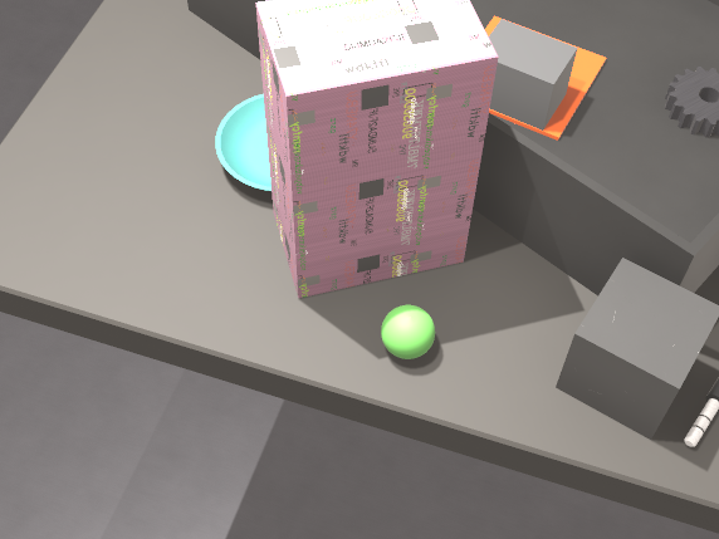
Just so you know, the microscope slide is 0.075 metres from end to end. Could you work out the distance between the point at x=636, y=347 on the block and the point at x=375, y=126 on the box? The distance from the point at x=636, y=347 on the block to the point at x=375, y=126 on the box is 0.164 metres.
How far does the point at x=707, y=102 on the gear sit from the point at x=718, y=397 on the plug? The vector from the point at x=718, y=397 on the plug to the point at x=707, y=102 on the gear has a length of 0.207 metres.
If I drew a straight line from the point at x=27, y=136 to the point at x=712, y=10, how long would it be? Going straight from the point at x=27, y=136 to the point at x=712, y=10 covers 0.465 metres.
